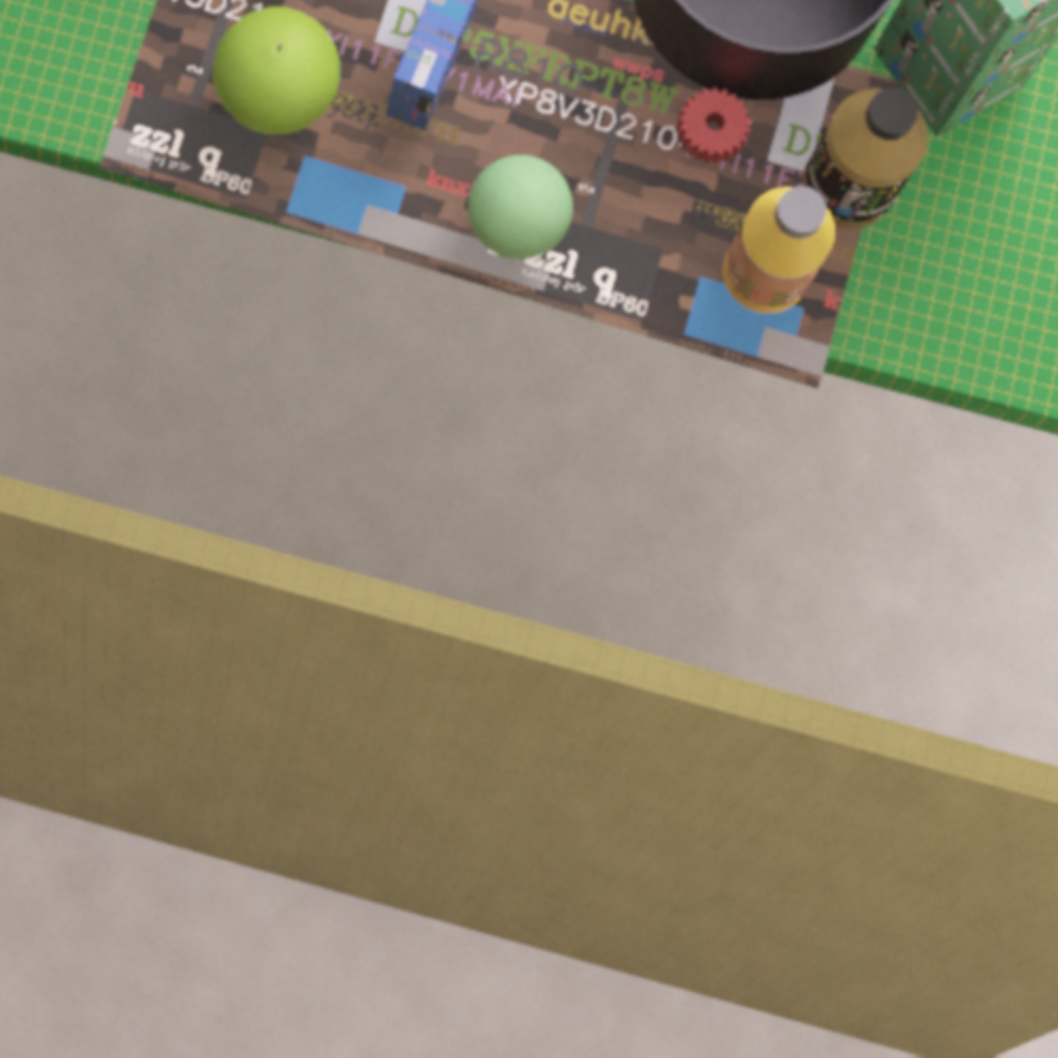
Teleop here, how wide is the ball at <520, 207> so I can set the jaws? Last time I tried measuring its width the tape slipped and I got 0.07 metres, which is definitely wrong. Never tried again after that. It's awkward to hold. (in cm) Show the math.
Depth ≈ 235.2 cm
Edges: (469, 207), (571, 207)
Size in pixels = 571 − 469 = 102 px
Focal length ≈ 3700 px
Real size = depth × size in pixels / focal length = 235.2 × 102 / 3700 = 6.5 cm
